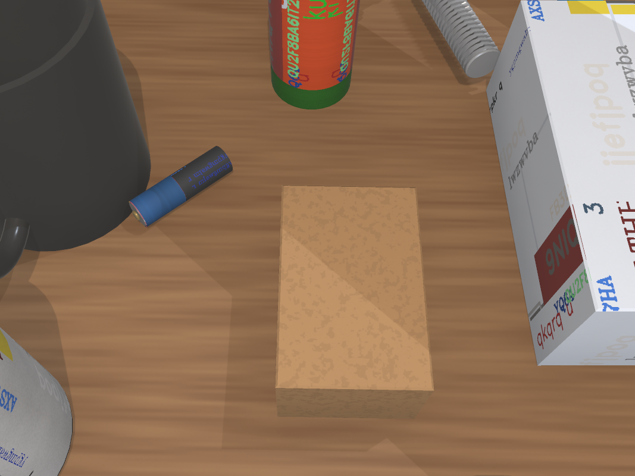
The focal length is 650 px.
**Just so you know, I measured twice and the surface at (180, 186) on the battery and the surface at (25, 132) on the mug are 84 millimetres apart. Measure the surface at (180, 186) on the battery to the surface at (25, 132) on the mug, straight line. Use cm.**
8.4 cm.

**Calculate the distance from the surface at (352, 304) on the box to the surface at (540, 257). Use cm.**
8.8 cm.

